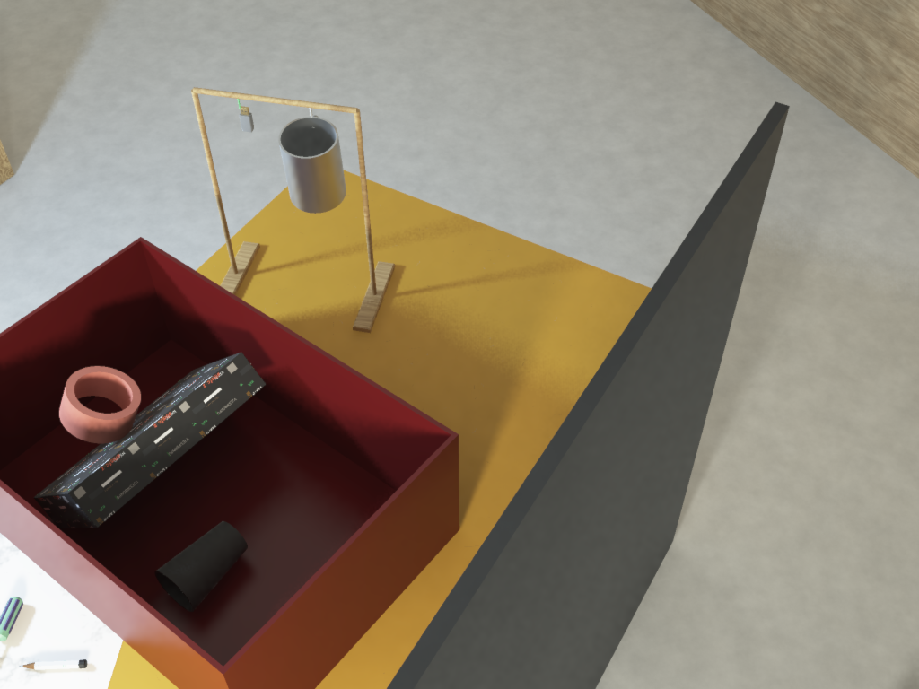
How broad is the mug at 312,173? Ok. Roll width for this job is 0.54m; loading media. 0.08m
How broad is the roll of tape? 0.1m
